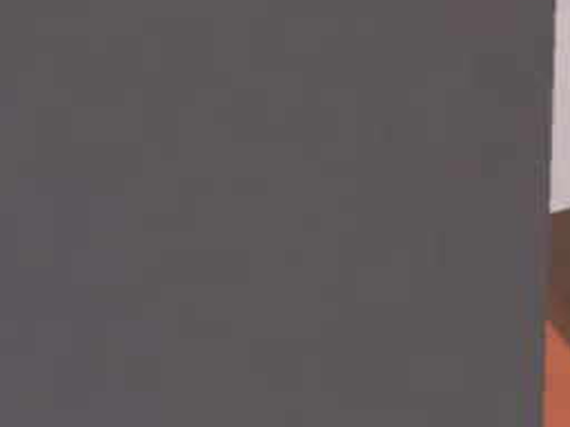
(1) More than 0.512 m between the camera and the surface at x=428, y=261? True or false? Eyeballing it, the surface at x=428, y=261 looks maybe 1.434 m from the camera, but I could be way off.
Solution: True
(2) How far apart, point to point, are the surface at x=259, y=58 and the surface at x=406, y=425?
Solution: Roughly 0.083 m.
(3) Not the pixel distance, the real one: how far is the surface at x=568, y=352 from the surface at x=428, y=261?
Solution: Estimated: 0.342 m.
